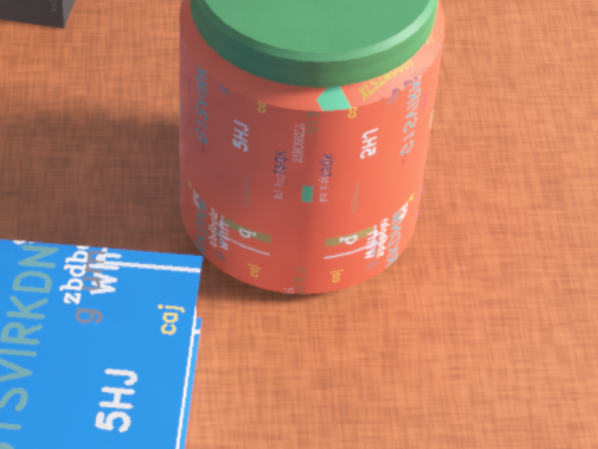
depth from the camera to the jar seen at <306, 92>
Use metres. 0.548 m
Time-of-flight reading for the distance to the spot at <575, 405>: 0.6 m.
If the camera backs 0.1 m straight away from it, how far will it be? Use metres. 0.7 m
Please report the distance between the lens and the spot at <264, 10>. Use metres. 0.551 m
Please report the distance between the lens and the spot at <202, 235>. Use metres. 0.622 m
